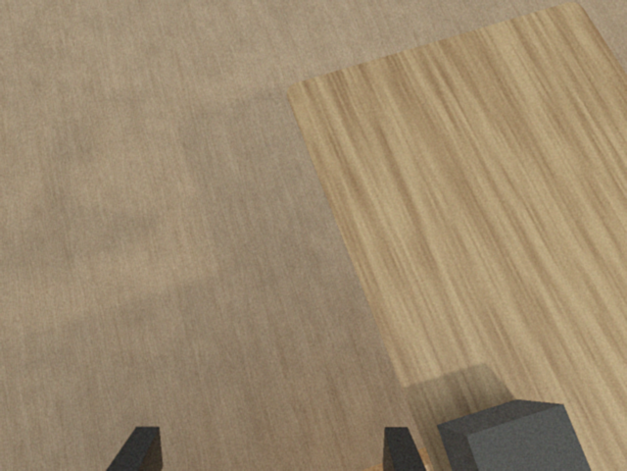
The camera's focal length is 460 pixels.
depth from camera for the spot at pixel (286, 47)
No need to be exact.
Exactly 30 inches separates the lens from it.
30 inches
